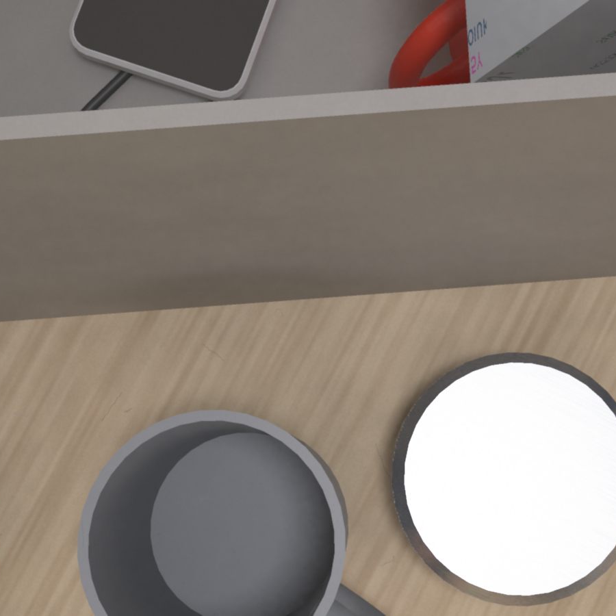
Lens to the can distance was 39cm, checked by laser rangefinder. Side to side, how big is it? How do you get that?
Distance from the camera = 39.0 cm (given)
Edges: (422, 395), (613, 563)
Span in pixels = √((613 − 422)² + (563 − 395)²) = 254 px
Focal length ≈ 1160 px
Actual span = distance from the camera × span in pixels ÷ focal length = 39.0 × 254 ÷ 1160 = 8.5 cm
